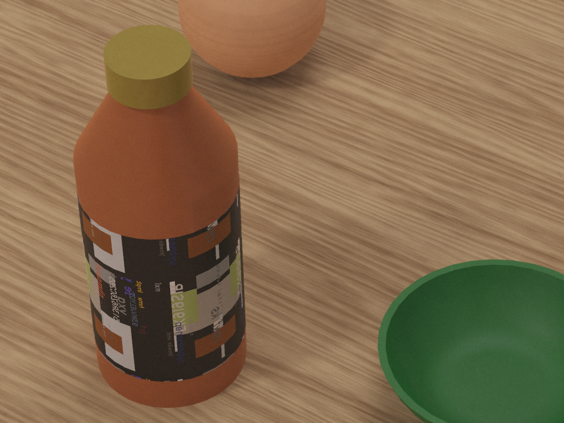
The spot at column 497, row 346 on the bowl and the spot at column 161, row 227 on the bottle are 6.2 in apart.
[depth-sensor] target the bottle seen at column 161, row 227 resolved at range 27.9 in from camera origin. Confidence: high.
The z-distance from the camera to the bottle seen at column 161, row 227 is 27.9 in.
